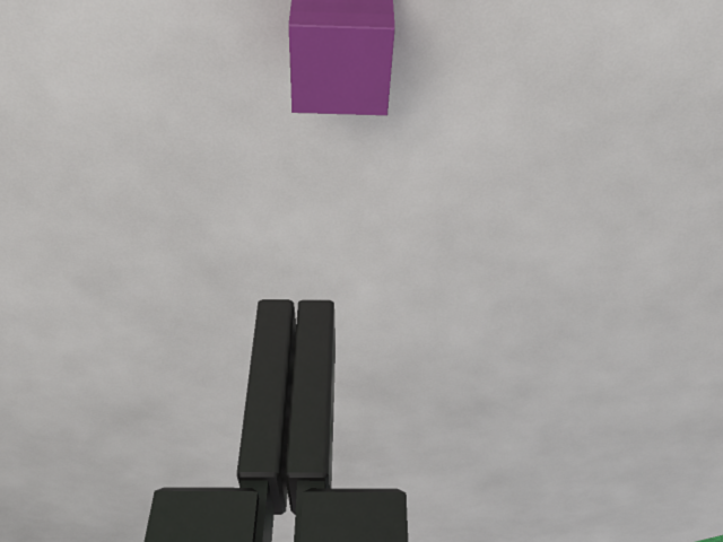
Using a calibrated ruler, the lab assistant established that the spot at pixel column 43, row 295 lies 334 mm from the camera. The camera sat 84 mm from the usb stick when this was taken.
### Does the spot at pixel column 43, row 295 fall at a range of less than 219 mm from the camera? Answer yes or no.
no

